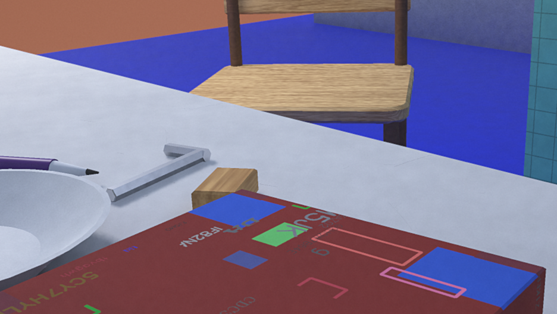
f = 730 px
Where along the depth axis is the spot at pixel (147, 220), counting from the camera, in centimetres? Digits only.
37.6

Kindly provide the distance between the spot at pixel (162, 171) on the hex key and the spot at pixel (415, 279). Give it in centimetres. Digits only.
22.6

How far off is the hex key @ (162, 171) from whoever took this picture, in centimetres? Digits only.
43.3

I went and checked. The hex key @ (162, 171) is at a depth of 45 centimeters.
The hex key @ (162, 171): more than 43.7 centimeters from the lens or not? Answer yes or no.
Yes.

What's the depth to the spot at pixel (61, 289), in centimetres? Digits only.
25.6

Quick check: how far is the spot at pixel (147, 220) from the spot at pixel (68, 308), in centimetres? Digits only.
15

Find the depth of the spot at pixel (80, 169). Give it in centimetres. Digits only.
45.2

